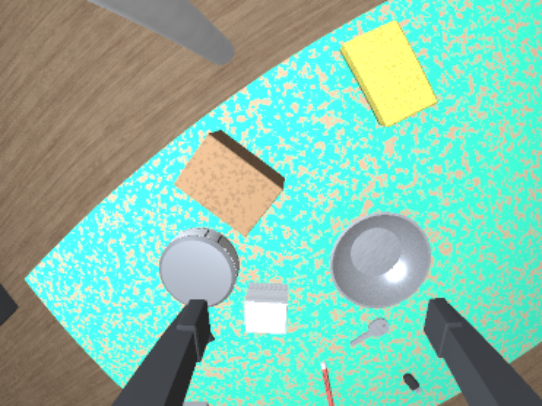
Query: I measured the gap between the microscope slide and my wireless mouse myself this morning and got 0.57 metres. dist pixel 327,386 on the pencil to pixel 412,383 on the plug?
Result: approximately 0.116 metres
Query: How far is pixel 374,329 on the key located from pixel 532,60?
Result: approximately 0.374 metres
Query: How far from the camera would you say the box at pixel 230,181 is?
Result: approximately 0.325 metres
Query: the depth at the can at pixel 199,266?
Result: approximately 0.375 metres
